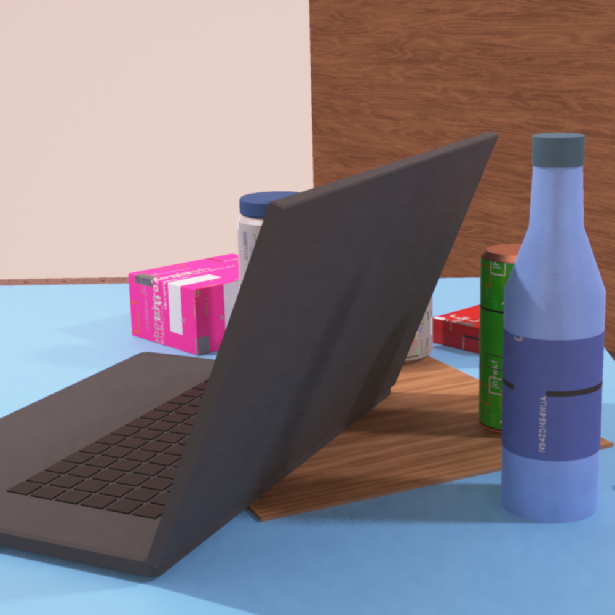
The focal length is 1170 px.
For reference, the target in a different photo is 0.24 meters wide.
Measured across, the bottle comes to 0.059 meters.
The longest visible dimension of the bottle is 0.234 meters.
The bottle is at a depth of 0.686 meters.
